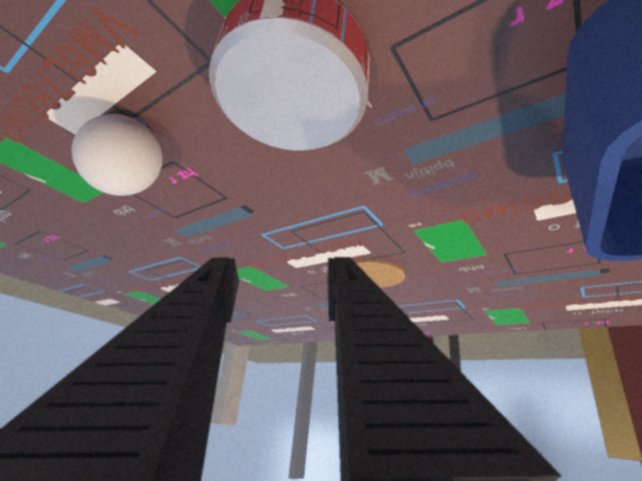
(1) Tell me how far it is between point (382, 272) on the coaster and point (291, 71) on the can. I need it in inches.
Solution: 12.8 inches
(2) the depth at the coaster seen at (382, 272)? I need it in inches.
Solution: 18.4 inches
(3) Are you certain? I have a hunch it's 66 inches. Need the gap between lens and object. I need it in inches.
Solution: 18.4 inches
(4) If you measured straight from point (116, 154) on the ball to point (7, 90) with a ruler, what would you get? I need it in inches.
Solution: 4 inches
